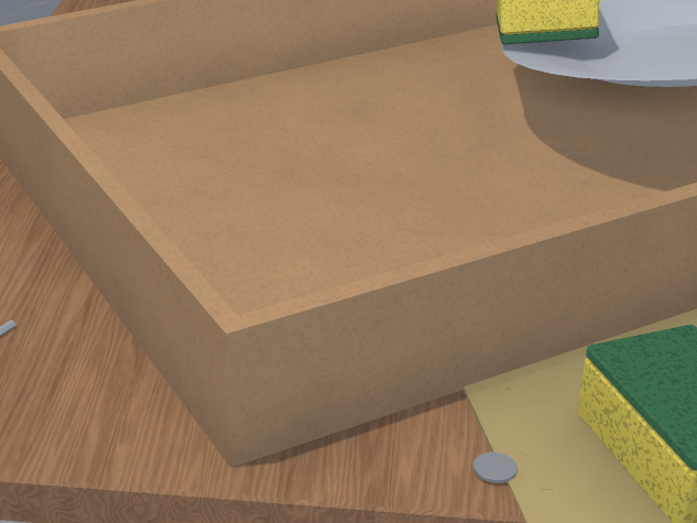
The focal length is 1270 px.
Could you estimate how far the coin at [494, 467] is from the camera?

58.1 centimetres

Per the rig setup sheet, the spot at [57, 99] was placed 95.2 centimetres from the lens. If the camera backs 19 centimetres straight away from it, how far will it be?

114.2 centimetres

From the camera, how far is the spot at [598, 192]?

87.7 centimetres

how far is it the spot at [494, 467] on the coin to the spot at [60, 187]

33 centimetres

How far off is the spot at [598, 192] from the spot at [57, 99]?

40.1 centimetres

